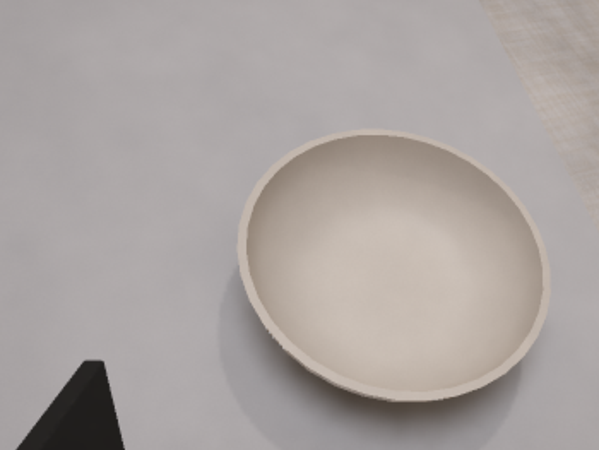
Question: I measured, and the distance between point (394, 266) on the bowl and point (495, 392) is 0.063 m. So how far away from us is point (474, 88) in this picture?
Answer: 0.331 m

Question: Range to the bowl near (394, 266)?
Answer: 0.26 m

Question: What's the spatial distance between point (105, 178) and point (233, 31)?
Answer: 0.105 m

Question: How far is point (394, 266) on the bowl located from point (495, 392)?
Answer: 0.063 m

